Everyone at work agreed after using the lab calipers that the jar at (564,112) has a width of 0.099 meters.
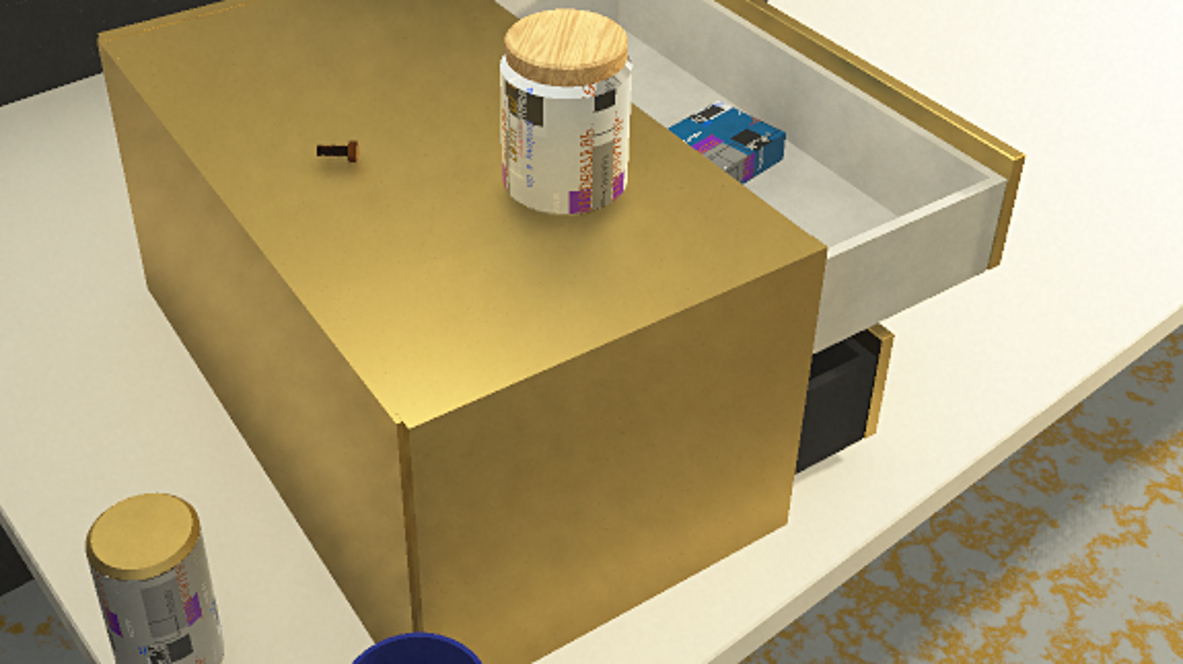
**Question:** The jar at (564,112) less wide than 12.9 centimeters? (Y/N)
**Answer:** Y.

